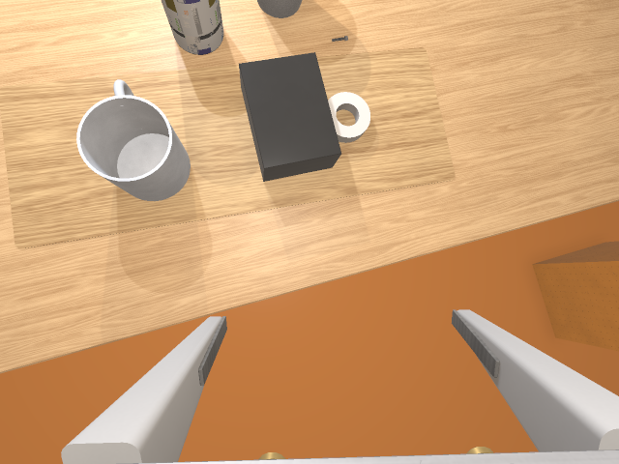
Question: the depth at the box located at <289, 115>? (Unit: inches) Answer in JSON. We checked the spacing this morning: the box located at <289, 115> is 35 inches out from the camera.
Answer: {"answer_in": 35}

